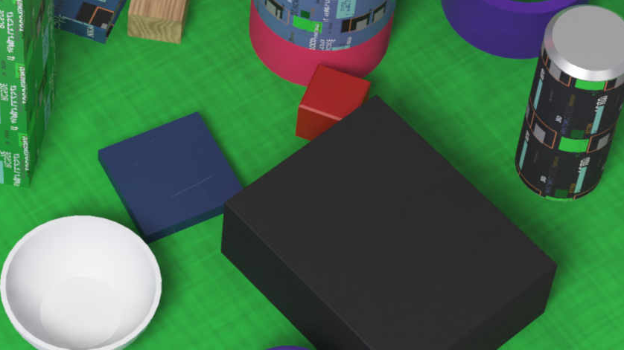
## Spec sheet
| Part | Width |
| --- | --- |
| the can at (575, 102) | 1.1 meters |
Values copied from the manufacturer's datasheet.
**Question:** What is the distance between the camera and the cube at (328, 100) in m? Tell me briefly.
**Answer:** Estimated at 1.56 meters.

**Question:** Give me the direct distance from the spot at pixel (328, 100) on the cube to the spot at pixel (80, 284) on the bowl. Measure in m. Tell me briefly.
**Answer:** About 0.19 meters.

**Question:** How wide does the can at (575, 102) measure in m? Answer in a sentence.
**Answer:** It looks closer to 0.05 meters, so I'd double-check that 1.1 meters.

